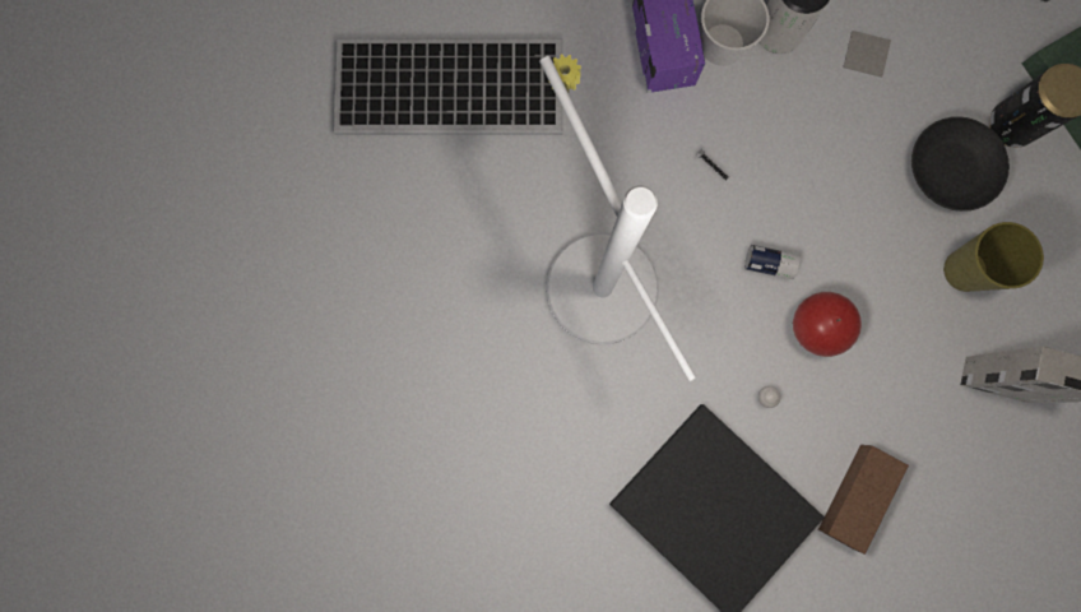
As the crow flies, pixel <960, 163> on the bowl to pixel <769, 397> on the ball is 40.4 cm.
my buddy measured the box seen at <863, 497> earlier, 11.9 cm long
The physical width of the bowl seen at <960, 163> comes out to 11.9 cm.
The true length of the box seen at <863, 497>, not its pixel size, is 11.9 cm.
